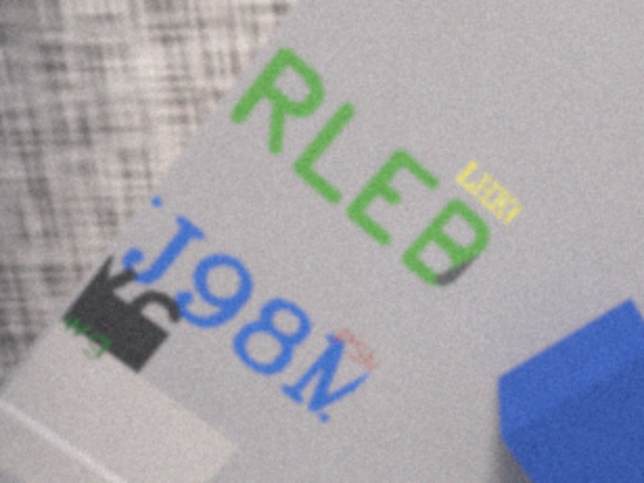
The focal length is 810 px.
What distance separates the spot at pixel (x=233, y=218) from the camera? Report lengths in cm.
11.4
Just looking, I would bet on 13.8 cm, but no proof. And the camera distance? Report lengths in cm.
11.4
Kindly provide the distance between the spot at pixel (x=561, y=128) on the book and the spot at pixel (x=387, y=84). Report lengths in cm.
2.3
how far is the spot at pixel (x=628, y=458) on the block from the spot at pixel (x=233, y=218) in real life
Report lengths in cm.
6.1
